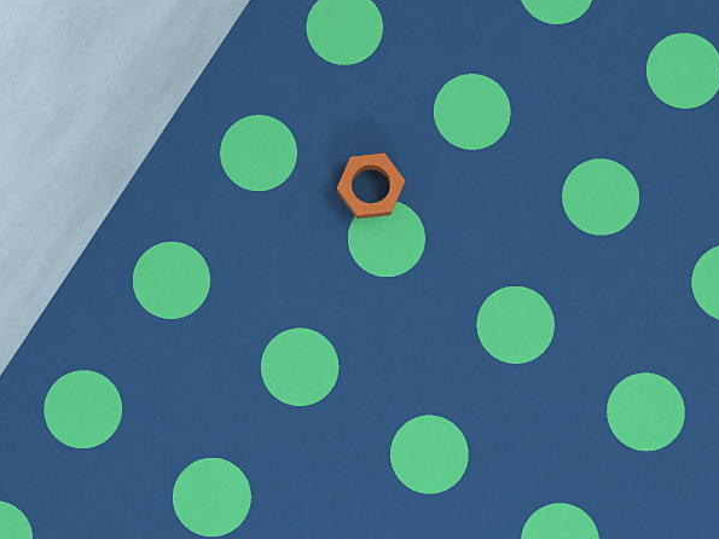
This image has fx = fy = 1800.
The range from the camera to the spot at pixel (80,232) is 37.8cm.
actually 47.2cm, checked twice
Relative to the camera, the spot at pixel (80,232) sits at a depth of 47.2cm.
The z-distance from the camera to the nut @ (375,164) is 48.4cm.
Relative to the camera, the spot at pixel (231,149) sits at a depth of 49.3cm.
